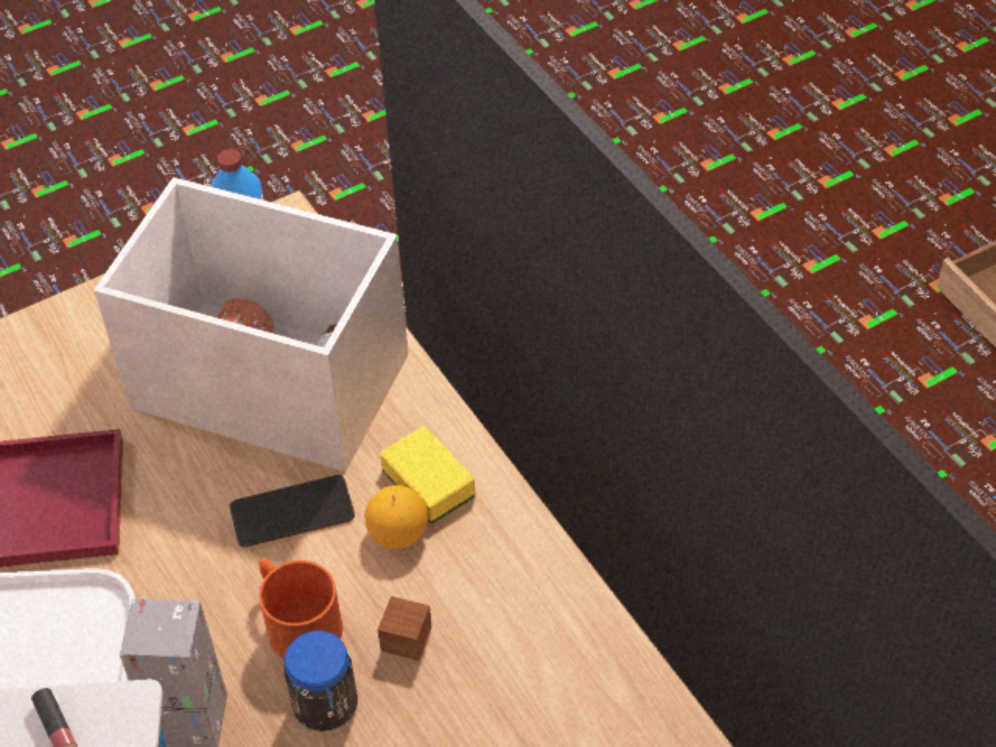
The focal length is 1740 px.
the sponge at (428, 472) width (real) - 0.2 feet
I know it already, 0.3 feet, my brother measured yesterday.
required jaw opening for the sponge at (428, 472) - 0.3 feet
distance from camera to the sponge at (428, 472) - 9.4 feet
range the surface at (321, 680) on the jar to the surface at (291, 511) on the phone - 1.4 feet
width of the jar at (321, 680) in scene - 0.3 feet
